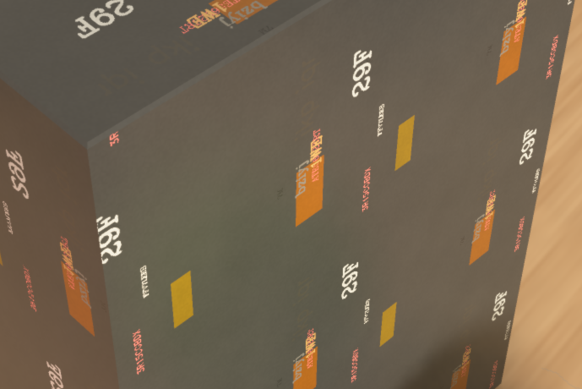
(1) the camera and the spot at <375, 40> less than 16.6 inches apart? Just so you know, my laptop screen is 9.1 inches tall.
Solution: Yes
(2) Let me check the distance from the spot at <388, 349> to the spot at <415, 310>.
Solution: 0.5 inches
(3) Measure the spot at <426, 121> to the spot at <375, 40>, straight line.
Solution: 1.7 inches
